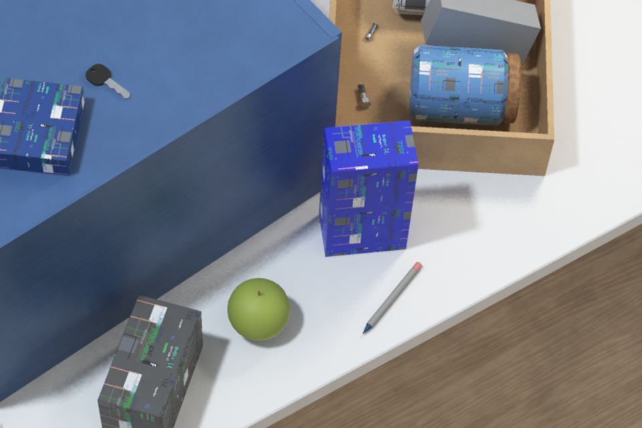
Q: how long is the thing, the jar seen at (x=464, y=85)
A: approximately 0.13 m
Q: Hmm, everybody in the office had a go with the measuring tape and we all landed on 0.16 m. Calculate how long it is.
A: 0.16 m
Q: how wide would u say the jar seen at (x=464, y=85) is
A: approximately 0.11 m
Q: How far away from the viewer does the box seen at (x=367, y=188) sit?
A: approximately 2.38 m
